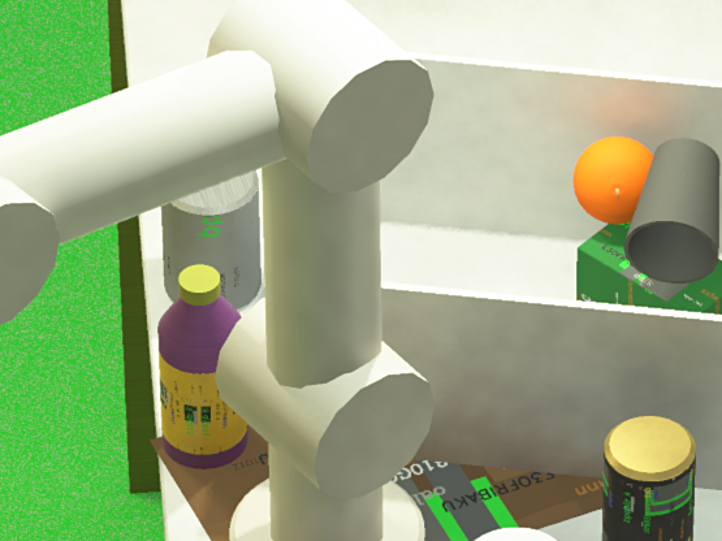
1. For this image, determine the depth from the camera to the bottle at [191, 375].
16.4 feet.
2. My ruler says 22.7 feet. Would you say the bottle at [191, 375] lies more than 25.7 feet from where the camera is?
No.
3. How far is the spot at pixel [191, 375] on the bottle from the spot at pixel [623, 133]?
1.8 feet.
